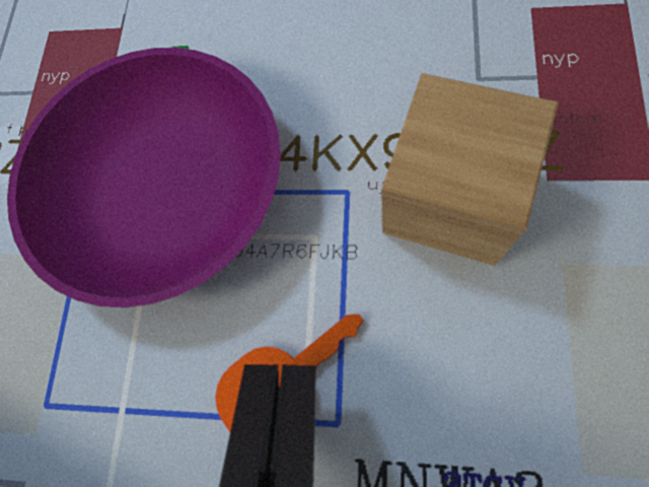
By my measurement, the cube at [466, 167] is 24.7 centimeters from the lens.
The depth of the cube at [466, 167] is 24.7 centimeters.
